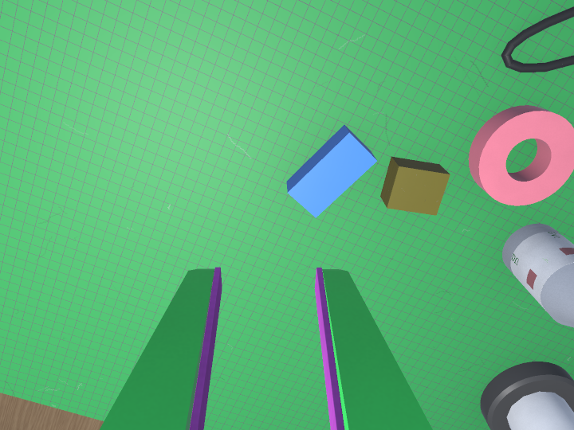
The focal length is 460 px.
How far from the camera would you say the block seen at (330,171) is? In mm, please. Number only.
321

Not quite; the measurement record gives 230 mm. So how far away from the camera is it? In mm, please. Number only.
230

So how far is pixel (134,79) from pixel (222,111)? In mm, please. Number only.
45

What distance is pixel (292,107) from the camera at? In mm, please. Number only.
233

